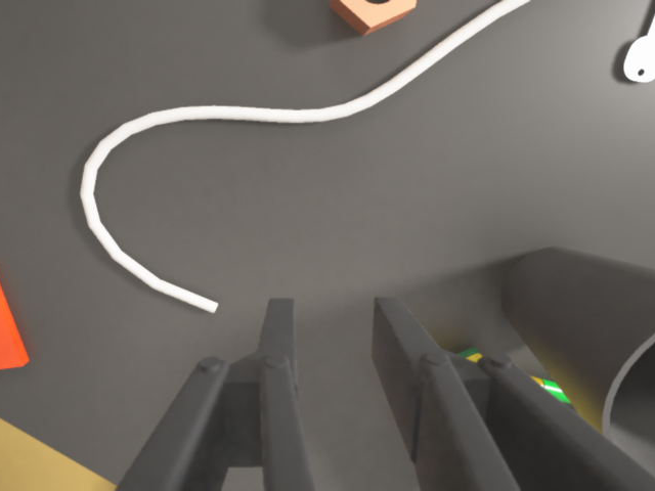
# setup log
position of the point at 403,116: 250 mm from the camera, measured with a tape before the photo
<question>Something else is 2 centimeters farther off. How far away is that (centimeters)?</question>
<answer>27 centimeters.</answer>
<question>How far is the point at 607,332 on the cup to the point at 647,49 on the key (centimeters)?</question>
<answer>~17.6 centimeters.</answer>
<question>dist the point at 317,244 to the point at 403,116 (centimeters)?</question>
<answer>~9.7 centimeters.</answer>
